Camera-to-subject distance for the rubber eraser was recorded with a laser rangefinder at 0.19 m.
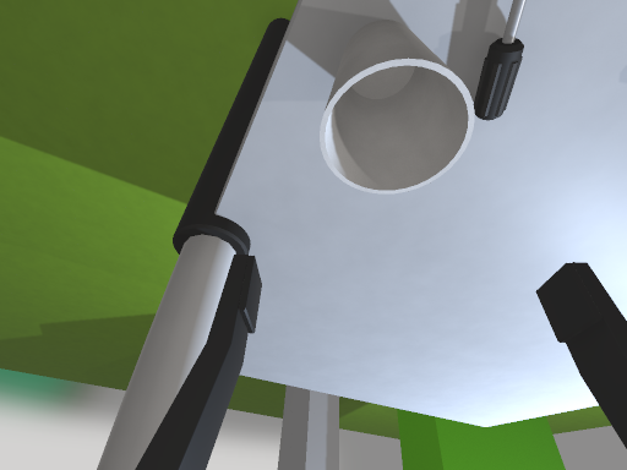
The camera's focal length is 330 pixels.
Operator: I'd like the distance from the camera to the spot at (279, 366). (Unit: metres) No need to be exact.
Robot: 0.74 m
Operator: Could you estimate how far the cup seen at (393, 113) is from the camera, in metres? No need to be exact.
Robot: 0.24 m
